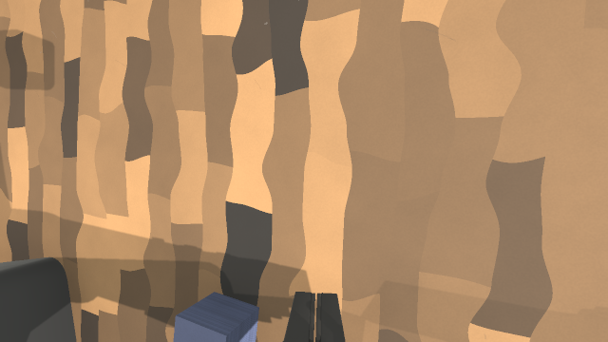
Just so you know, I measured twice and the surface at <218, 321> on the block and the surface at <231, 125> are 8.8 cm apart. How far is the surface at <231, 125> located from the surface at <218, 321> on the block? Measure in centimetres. It comes to 8.8 cm.
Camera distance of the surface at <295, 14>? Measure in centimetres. The depth is 13.8 cm.
